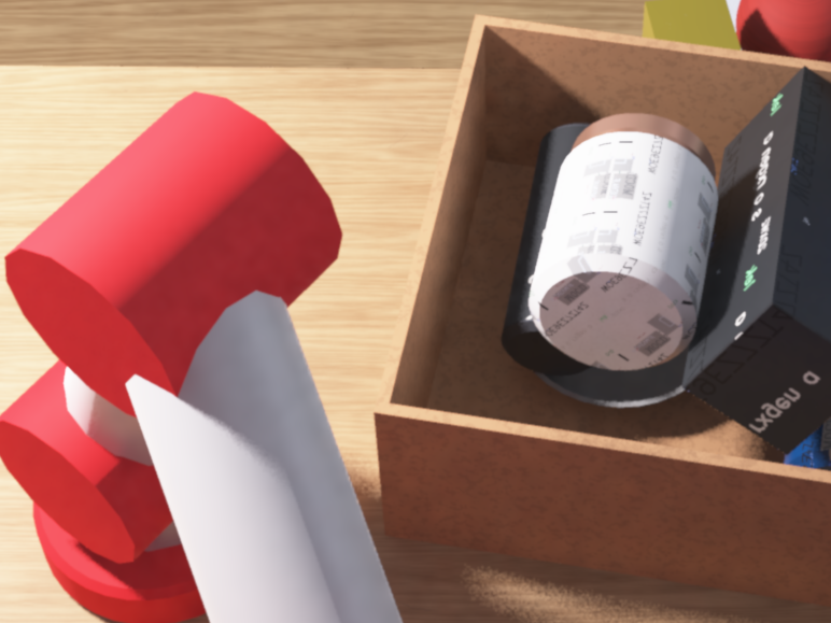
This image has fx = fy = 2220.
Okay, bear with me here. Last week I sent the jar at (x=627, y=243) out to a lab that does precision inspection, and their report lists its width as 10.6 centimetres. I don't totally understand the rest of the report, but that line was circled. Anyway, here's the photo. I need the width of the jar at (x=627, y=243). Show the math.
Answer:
Real size ≈ 10.6 cm (as stated)
So the width is 10.6 cm.
